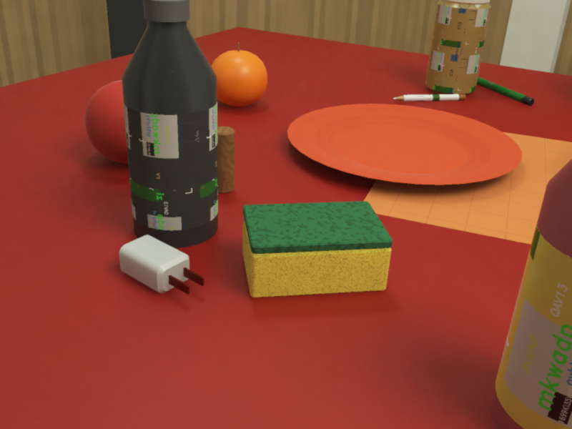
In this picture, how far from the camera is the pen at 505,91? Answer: 86.1 cm.
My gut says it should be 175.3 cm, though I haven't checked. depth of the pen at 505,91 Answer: 86.1 cm.
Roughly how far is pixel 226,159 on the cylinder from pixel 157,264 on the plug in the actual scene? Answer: 15.8 cm.
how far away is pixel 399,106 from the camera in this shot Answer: 74.6 cm.
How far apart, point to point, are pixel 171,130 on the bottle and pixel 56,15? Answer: 310.1 cm.
